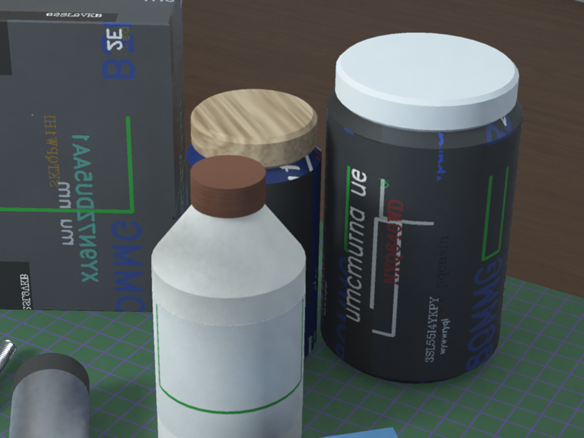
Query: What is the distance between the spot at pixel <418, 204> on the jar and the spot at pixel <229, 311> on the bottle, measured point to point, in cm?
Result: 10.2 centimeters
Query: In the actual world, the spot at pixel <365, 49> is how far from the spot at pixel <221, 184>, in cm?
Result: 12 centimeters
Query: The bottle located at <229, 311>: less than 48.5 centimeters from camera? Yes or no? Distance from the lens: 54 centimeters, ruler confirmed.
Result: no
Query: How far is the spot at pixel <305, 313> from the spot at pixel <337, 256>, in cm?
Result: 3.2 centimeters
